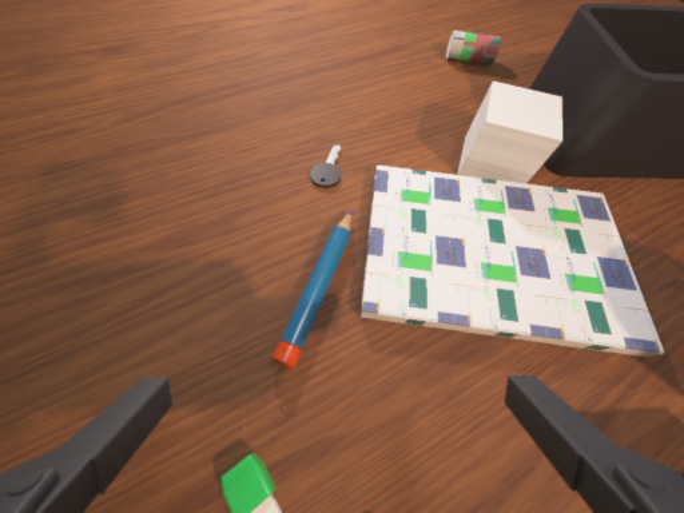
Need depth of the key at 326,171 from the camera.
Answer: 24 cm
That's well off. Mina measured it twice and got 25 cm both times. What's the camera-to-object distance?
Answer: 25 cm
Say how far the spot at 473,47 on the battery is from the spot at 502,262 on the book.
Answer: 26.9 cm
